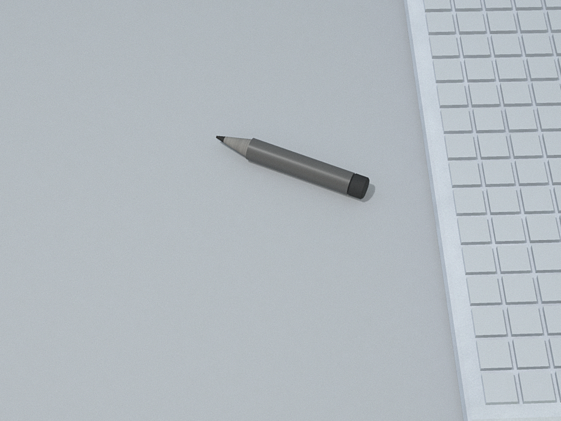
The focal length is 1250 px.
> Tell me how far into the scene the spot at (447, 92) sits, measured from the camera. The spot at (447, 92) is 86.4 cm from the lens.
86.4 cm
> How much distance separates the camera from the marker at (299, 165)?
83.3 cm
